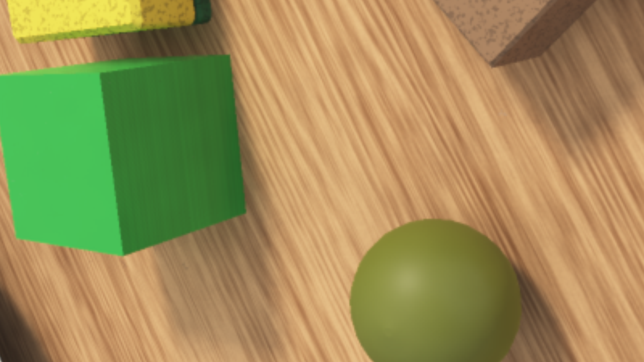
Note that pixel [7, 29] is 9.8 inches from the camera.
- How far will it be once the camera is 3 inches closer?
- That would be 6.8 inches.
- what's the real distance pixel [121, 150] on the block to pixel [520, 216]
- I get 3.1 inches.
